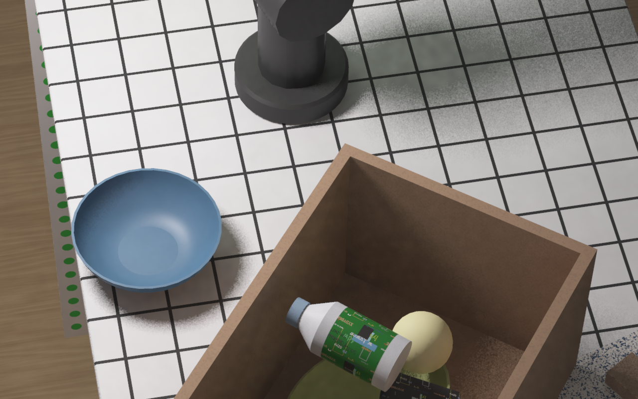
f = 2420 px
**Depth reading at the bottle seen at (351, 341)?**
2.49 meters

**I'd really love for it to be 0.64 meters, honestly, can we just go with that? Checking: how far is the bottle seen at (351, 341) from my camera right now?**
2.49 meters

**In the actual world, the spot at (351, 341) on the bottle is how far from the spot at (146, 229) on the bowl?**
0.42 meters

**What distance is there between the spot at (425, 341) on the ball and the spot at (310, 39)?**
0.46 meters

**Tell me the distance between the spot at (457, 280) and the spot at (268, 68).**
0.39 meters

